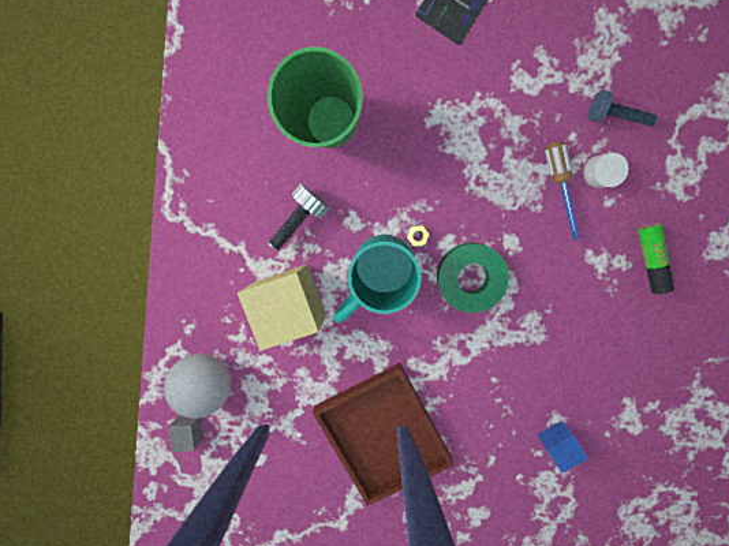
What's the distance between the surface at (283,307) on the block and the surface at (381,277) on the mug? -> 11.2 cm.
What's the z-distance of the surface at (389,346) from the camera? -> 50.3 cm.
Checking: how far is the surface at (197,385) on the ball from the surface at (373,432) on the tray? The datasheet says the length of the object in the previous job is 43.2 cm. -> 20 cm.
